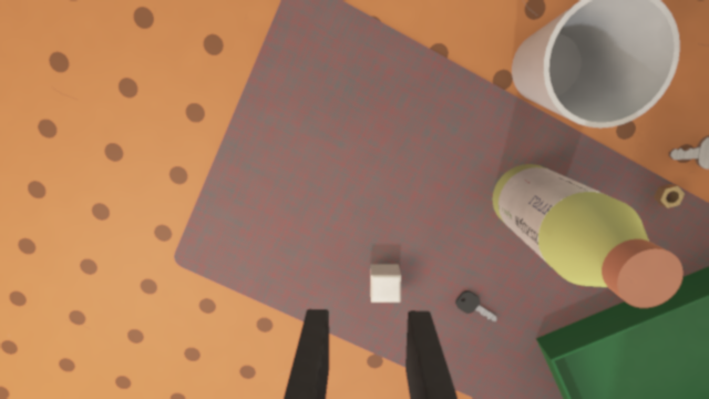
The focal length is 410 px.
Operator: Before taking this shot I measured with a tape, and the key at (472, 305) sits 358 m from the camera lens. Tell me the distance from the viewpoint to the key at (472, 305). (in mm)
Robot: It looks closer to 358 mm, so I'd double-check that 358 m.
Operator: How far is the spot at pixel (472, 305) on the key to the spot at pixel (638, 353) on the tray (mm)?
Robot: 159 mm
